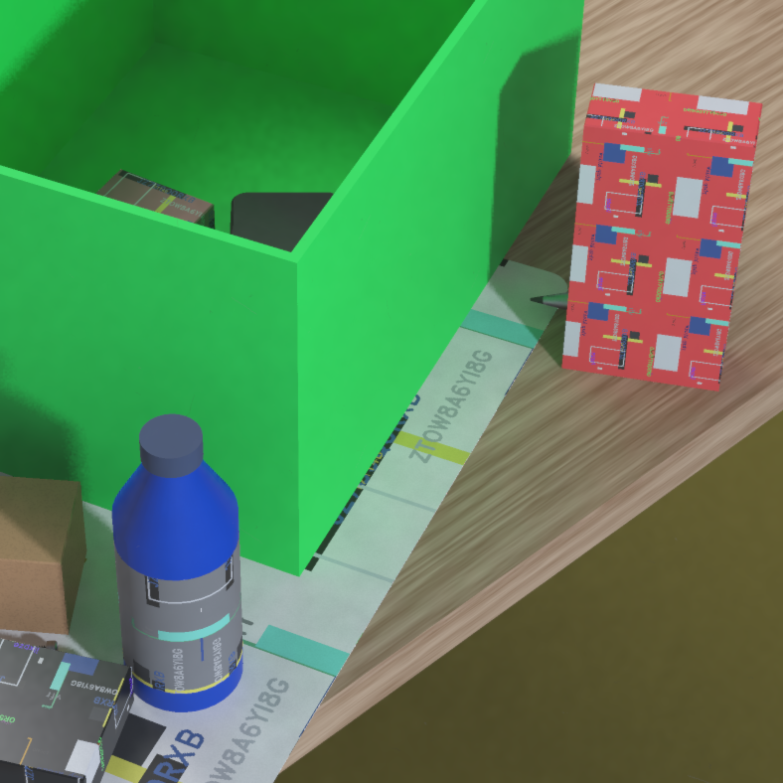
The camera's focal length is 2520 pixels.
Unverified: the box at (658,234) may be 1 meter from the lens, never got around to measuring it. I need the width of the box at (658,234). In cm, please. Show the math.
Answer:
Depth ~ 136.3 cm
Opposite edges: (575, 223), (740, 247)
Apparent size = sqrt((740 - 575)**2 + (247 - 223)**2) = 167 px
Actual size = depth * apparent size / focal length = 136.3 * 167 / 2520 = 9.0 cm
